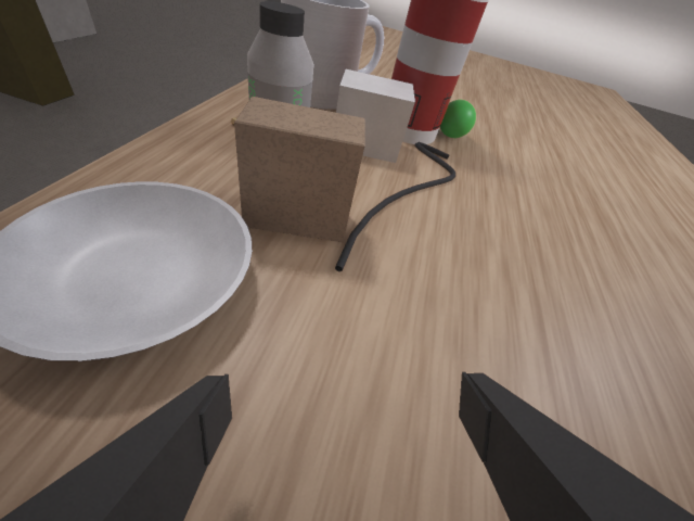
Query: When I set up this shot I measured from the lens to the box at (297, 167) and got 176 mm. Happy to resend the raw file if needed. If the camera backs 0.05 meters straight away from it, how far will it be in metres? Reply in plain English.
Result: That would be 0.226 meters.
